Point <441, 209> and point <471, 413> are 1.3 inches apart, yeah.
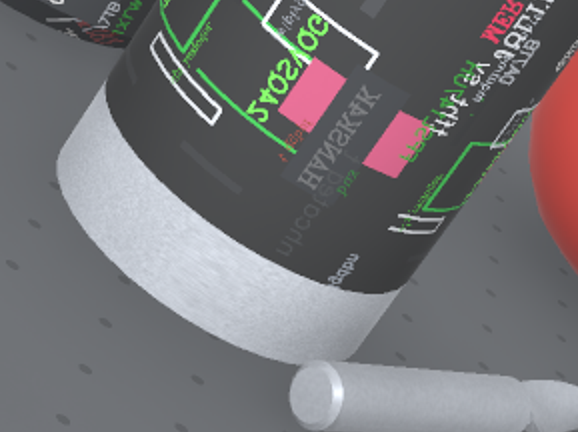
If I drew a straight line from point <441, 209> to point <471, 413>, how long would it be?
1.3 inches
